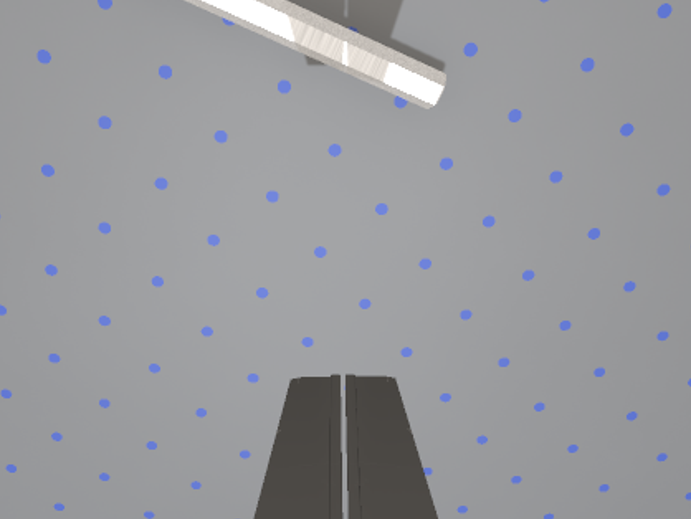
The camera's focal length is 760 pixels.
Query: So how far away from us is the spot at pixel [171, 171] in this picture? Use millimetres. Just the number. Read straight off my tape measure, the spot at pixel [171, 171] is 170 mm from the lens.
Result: 170
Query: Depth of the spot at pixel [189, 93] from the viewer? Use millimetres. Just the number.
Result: 162
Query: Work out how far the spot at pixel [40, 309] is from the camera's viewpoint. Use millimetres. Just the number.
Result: 185
